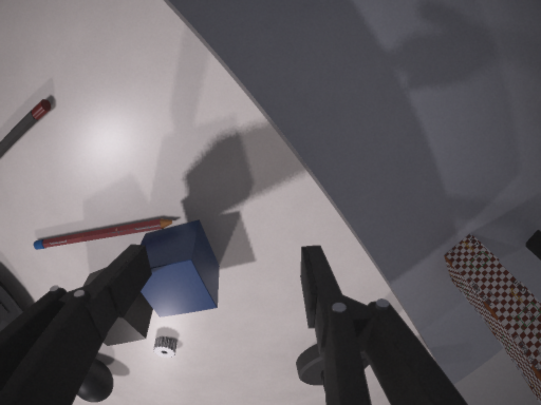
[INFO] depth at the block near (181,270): 0.137 m
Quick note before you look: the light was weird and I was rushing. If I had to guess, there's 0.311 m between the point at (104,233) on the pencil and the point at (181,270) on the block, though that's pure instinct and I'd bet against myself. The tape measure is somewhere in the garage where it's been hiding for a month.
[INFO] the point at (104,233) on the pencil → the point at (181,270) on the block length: 0.071 m
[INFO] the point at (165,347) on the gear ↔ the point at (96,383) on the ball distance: 0.112 m
